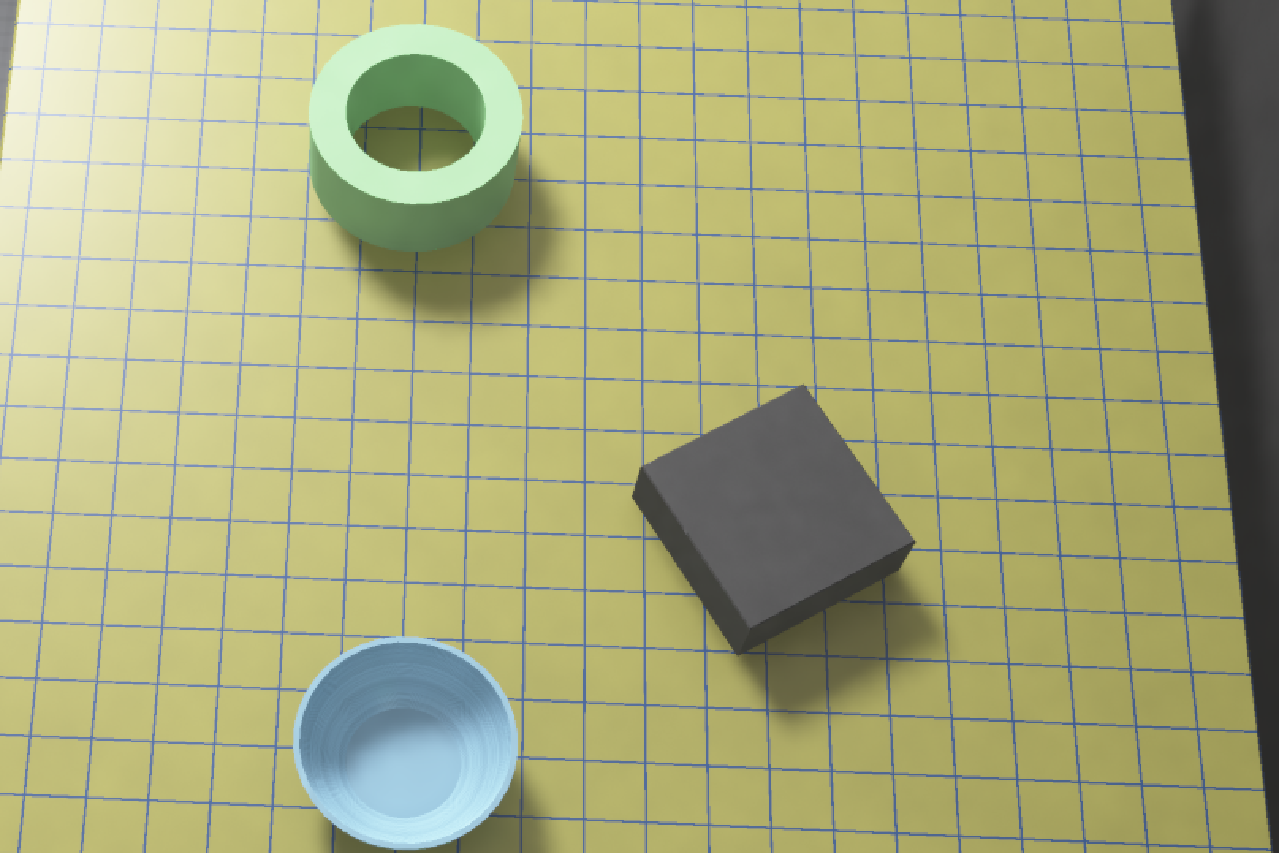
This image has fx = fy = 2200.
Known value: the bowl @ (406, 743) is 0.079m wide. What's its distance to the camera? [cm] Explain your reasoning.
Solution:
True span ≈ 7.9 cm (your figure)
Endpoints: (293, 743), (516, 743)
Span in the image = 516 − 293 = 223 px
Depth = focal length × true span ÷ span in the image = 2200 × 7.9 ÷ 223 = 77.9 cm
